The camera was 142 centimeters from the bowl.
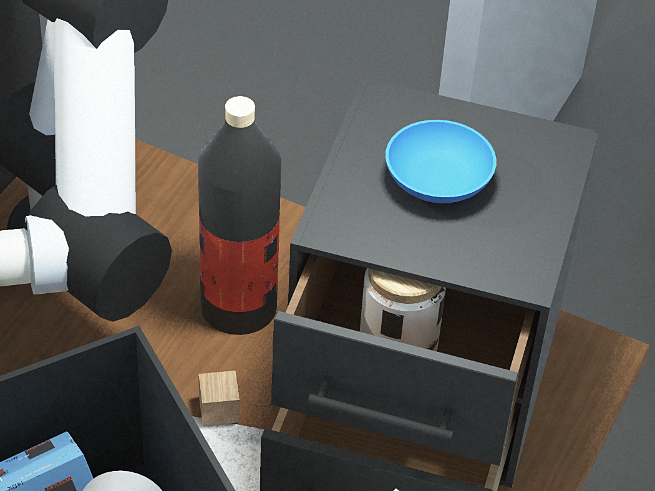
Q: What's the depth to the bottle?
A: 149 centimeters.
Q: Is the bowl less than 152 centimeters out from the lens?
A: Yep.
